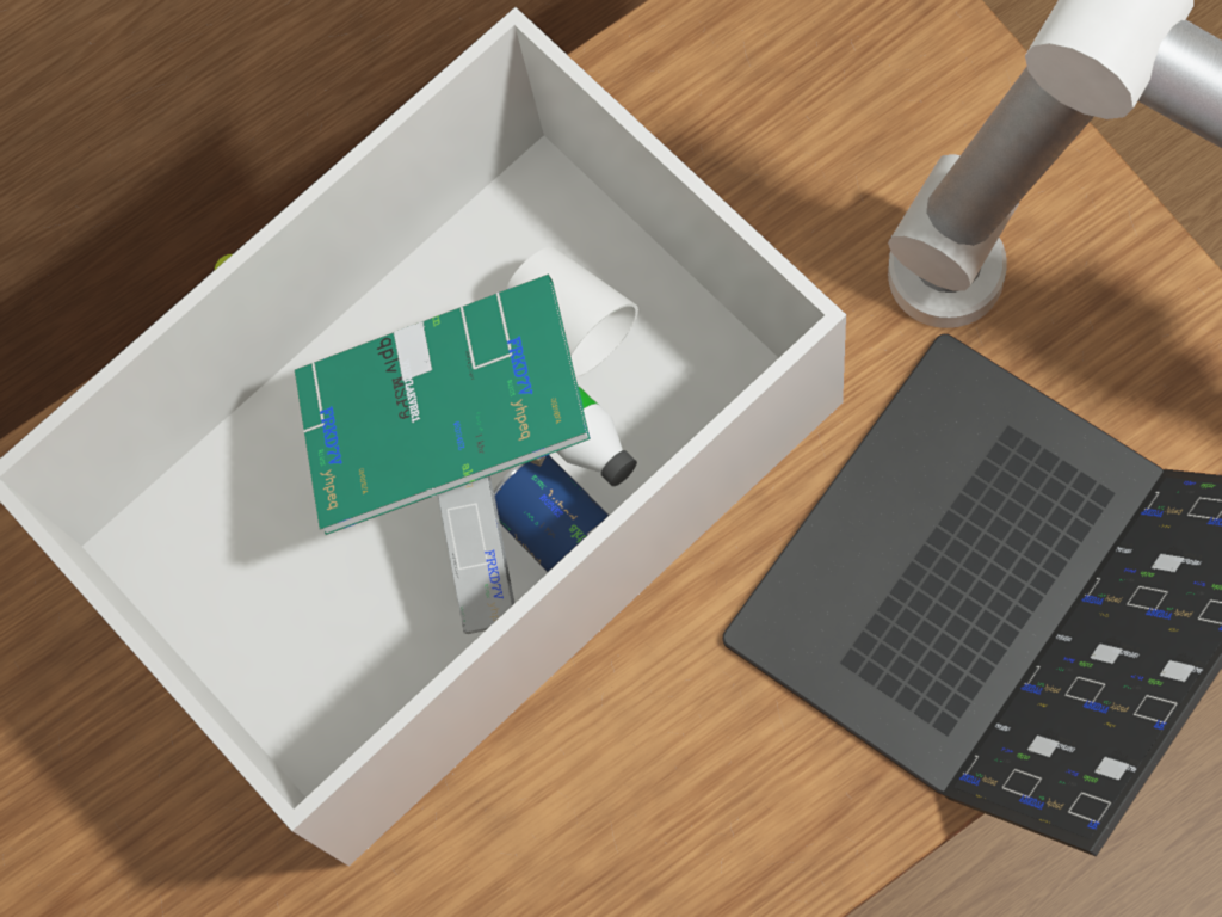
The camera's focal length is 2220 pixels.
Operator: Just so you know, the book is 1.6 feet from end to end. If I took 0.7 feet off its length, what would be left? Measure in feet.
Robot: 0.9 feet
